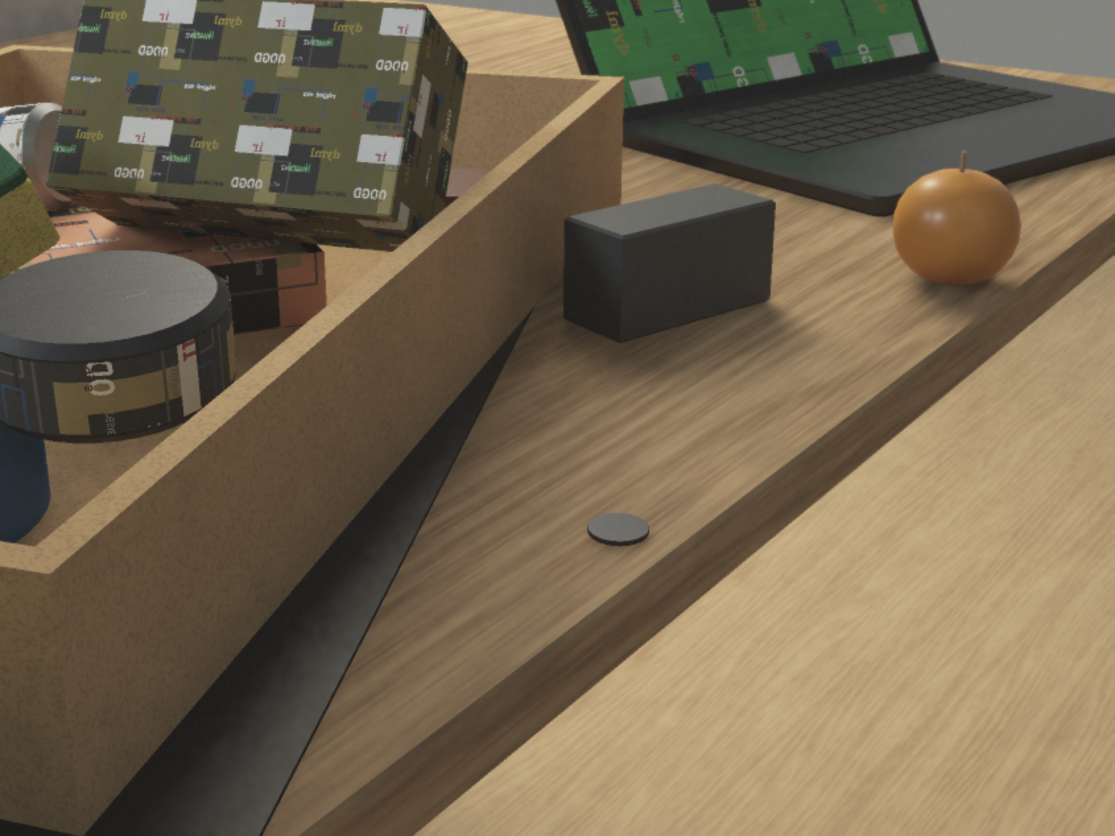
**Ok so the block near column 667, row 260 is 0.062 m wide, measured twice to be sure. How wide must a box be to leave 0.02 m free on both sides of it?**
0.102 m.

